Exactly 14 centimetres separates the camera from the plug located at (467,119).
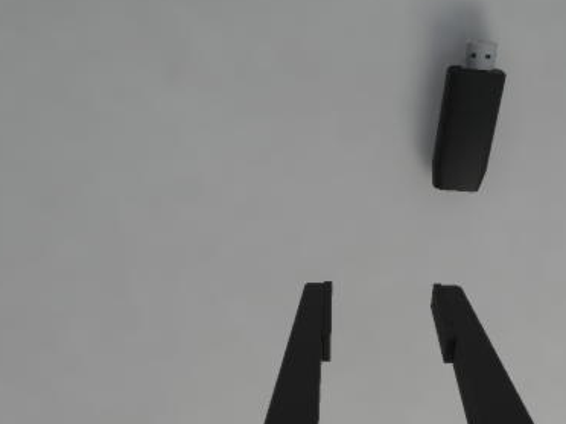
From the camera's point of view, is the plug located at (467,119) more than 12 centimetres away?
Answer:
yes
